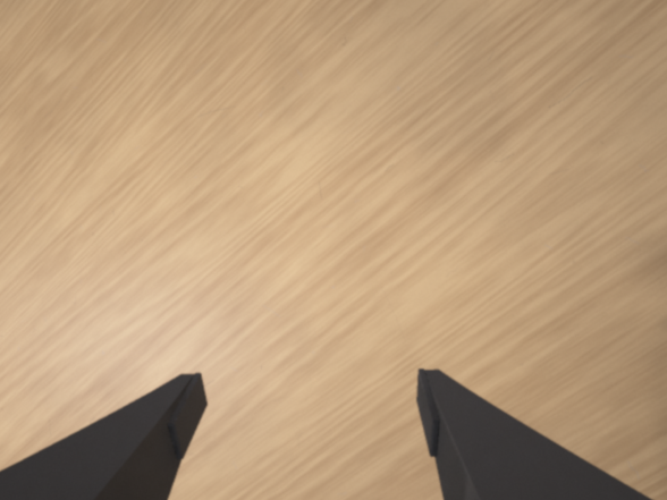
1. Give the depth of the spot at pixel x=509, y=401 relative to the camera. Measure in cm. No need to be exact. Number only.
16
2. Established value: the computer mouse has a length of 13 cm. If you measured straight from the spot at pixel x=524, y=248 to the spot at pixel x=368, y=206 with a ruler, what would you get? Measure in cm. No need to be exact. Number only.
8
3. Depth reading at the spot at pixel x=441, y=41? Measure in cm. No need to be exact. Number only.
19
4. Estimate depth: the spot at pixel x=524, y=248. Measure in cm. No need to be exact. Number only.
17
